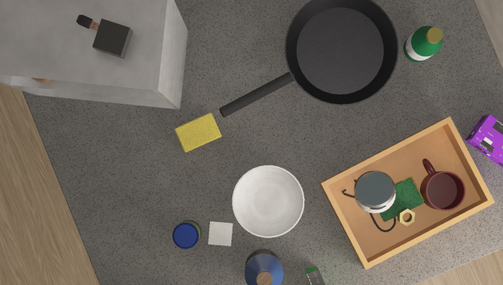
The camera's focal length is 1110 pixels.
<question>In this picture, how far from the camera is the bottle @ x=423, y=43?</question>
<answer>2.2 m</answer>
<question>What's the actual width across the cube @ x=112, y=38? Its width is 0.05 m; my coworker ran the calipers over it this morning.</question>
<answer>0.05 m</answer>
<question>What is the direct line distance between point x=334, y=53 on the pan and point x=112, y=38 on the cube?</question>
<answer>0.67 m</answer>
